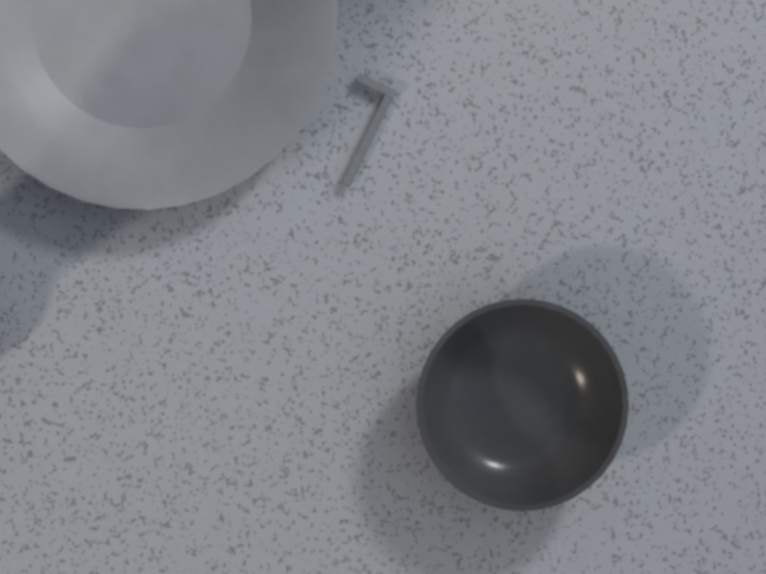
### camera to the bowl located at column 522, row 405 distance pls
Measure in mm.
920

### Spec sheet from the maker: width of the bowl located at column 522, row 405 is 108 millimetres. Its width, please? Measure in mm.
108

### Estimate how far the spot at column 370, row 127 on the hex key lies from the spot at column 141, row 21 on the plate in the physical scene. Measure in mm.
133

